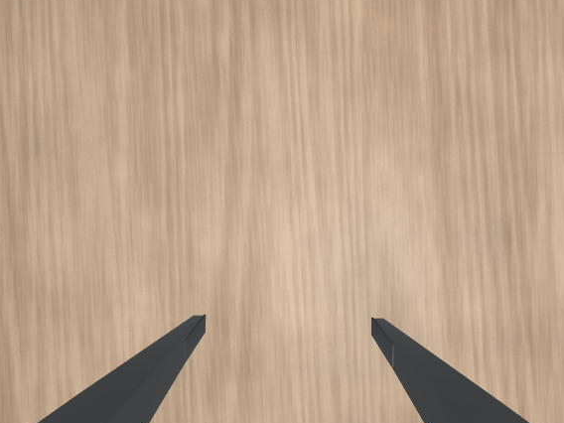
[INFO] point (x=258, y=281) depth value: 0.143 m
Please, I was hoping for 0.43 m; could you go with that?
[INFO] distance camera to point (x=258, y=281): 0.143 m
